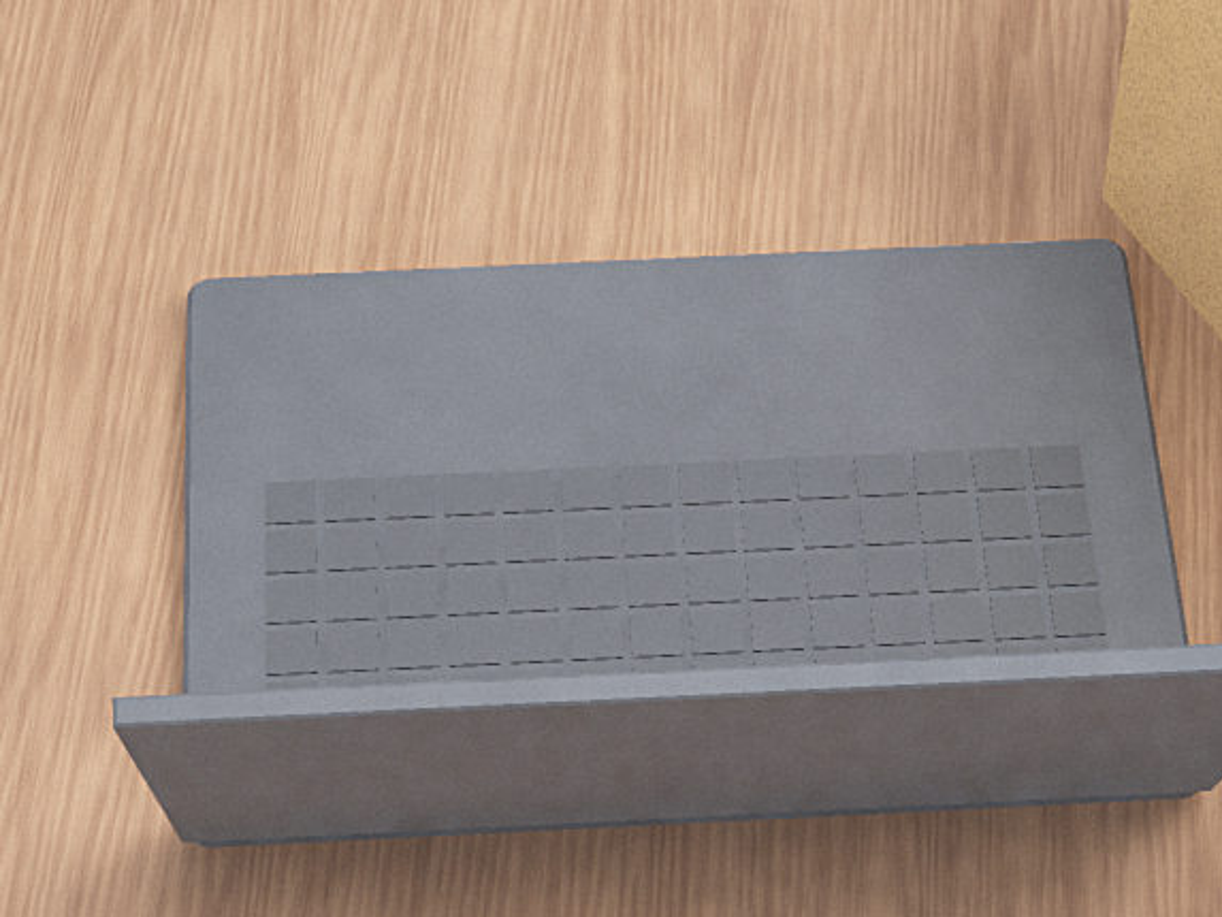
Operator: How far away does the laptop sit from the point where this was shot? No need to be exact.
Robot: ~4 ft.
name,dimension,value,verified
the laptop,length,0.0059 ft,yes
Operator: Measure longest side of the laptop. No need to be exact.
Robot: It looks closer to 1 ft, so I'd double-check that 0.0059 ft.
